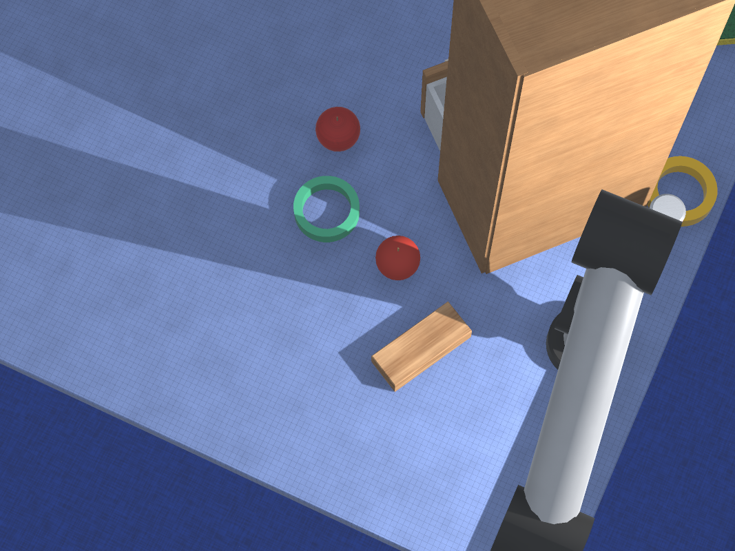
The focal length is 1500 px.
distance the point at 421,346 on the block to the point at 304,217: 0.9 feet
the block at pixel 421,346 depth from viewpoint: 7.3 feet
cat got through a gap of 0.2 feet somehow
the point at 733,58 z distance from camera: 8 feet
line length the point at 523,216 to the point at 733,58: 1.8 feet
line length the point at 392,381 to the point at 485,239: 0.8 feet
